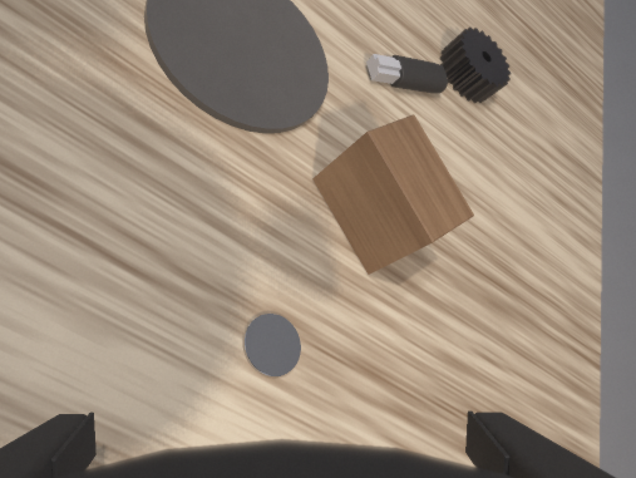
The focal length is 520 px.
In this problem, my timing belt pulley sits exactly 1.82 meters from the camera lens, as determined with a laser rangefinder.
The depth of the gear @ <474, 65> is 0.31 meters.
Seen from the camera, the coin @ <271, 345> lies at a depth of 0.19 meters.
